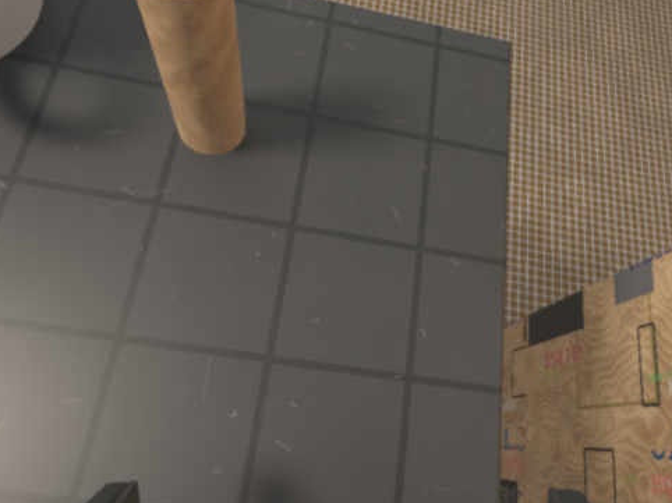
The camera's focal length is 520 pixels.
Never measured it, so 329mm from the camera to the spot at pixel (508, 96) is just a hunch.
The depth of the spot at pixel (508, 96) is 243mm.
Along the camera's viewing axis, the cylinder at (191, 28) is 149mm out.
